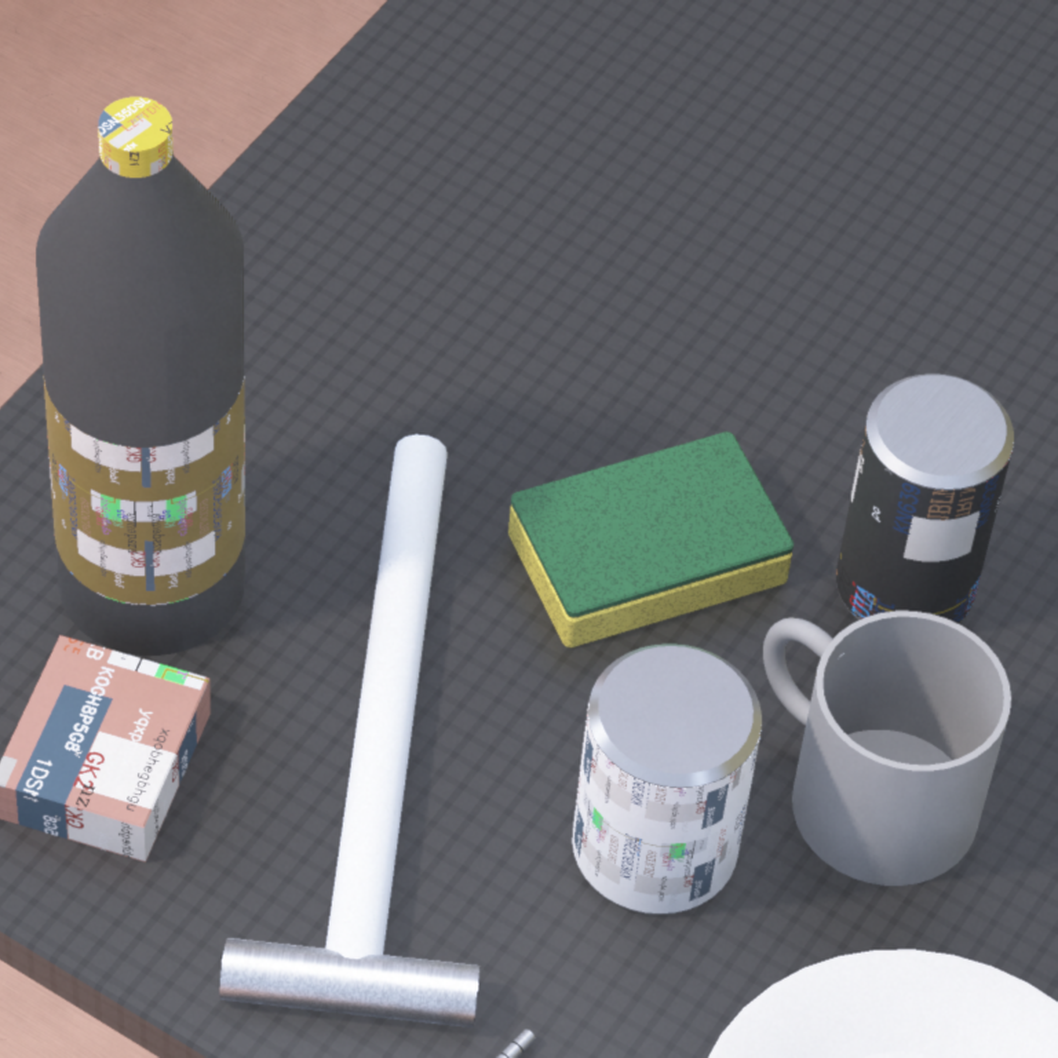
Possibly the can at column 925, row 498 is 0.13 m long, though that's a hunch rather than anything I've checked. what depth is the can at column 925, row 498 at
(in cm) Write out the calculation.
Real span: about 11.3 cm
Edge pixels: (903, 610), (951, 376)
Span in pixels = sqrt((951 - 903)^2 + (610 - 376)^2) = 239 px
Focal length: about 3820 px
Distance = focal length * real span / span in pixels = 3820 * 11.3 / 239 = 180.6 cm
